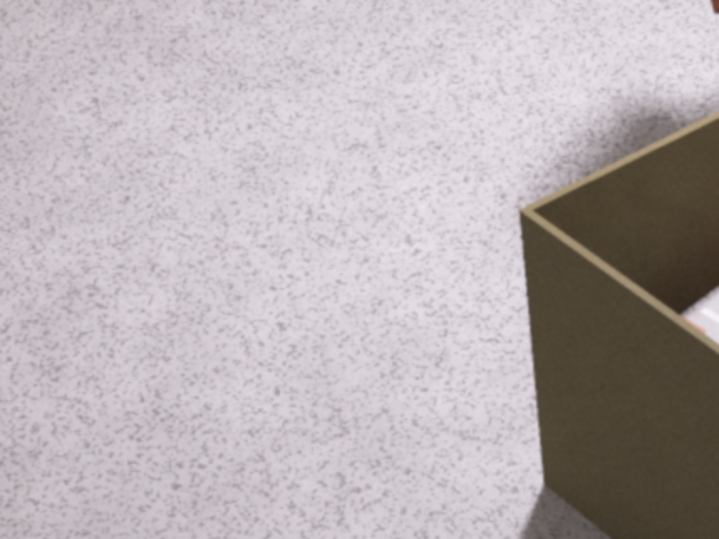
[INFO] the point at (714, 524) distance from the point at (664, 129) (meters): 0.55
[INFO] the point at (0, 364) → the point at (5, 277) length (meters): 0.1
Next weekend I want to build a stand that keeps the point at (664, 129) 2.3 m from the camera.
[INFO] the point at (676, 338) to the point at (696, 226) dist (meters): 0.2
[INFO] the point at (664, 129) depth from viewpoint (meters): 2.21
